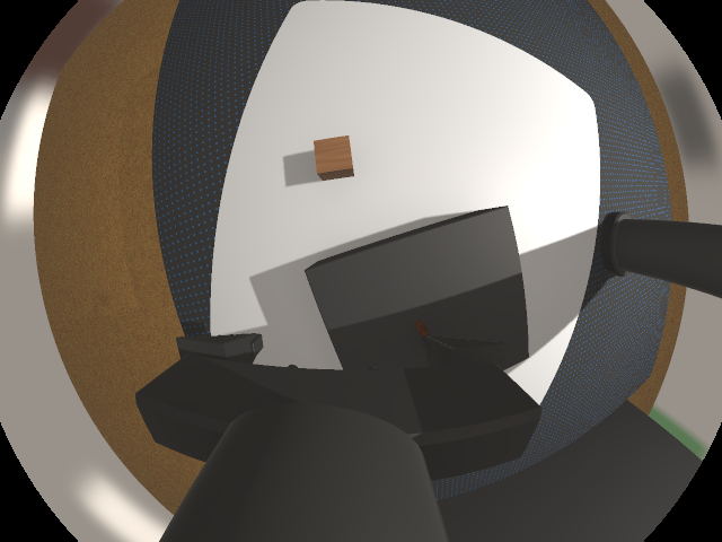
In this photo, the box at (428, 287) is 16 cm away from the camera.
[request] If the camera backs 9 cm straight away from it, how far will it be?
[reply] That comes to 25 cm.
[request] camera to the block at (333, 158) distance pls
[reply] 17.2 cm.
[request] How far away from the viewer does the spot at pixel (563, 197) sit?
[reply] That's 19.9 cm.
